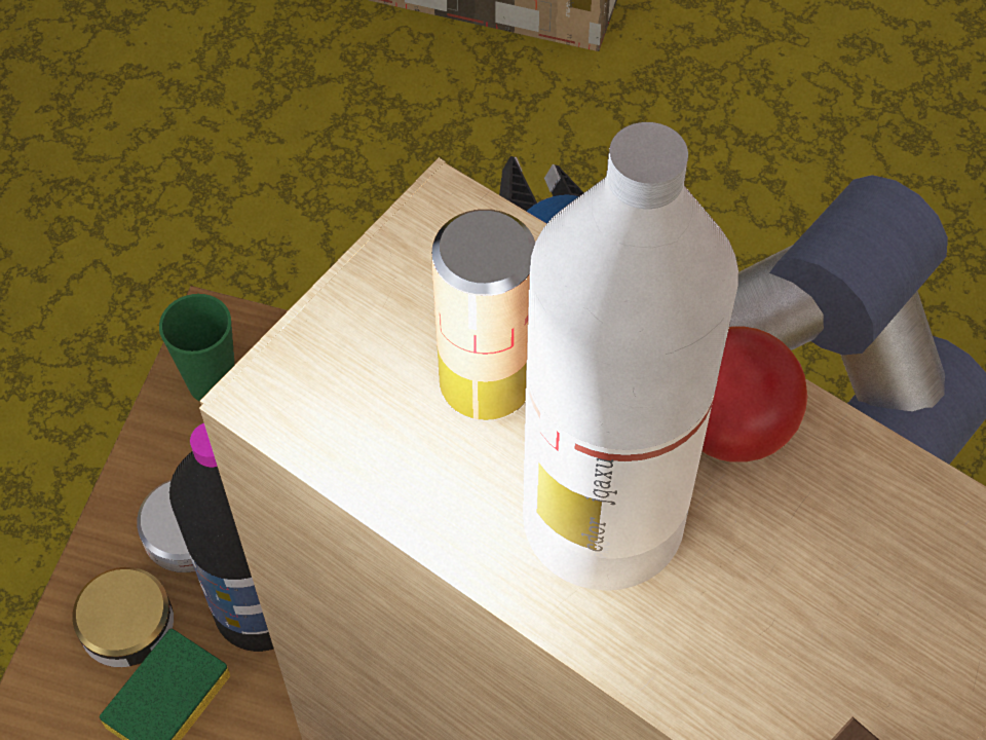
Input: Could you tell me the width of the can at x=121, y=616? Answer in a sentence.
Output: I'd say 8.5cm.
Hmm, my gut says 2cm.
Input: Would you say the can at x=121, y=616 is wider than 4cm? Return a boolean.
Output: True
